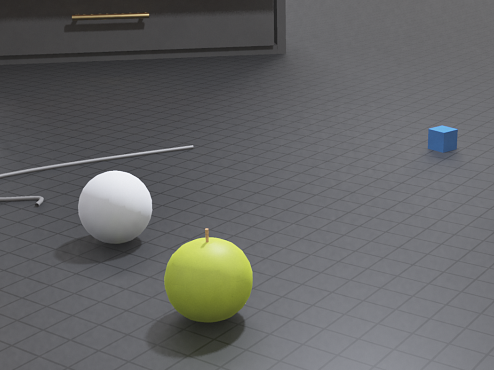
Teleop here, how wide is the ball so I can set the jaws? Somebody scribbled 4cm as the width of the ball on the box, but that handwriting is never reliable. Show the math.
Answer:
Distance ≈ 80.6 cm
Endpoints: (78, 207), (151, 207)
Size in the image = 151 - 78 = 73 px
Focal length ≈ 900 px
True size = distance * size in the image / focal length = 80.6 * 73 / 900 = 6.5 cm
